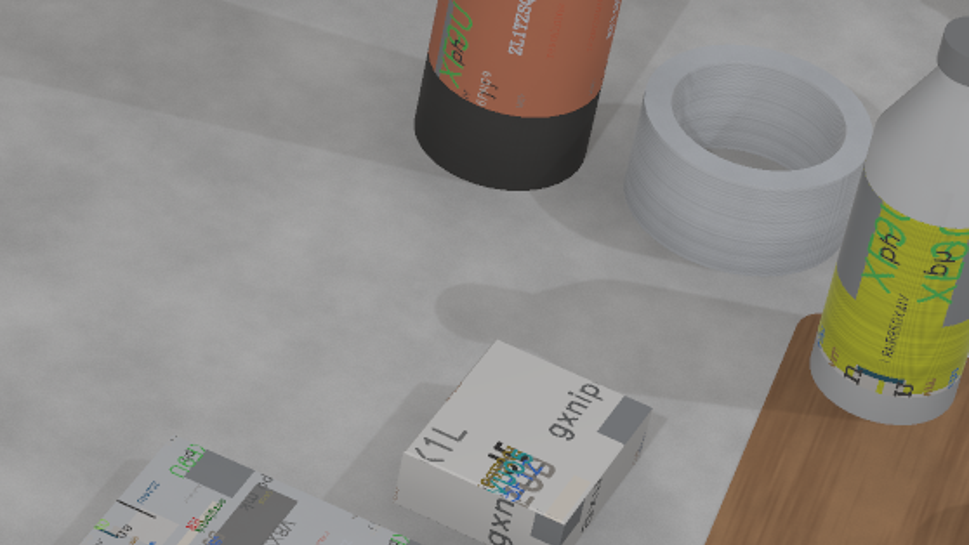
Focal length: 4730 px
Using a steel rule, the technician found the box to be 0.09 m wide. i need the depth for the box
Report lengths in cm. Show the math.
Actual size ≈ 9.0 cm, as given
Edge pixels: (433, 414), (611, 495)
Apparent size = √((611 − 433)² + (495 − 414)²) = 196 px
Distance = focal length × actual size / apparent size = 4730 × 9.0 / 196 = 217.2 cm
